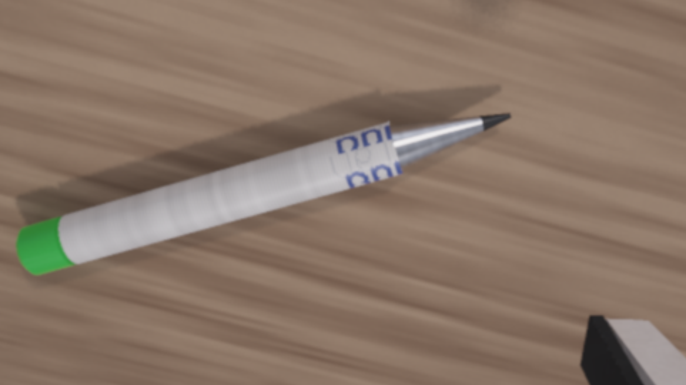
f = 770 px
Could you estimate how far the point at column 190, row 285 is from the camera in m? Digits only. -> 0.164
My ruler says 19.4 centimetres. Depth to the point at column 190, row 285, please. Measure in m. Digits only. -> 0.194
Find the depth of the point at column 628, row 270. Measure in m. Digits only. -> 0.193
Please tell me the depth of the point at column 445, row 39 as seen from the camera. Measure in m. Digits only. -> 0.169
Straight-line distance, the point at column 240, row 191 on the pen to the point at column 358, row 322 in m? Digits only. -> 0.052
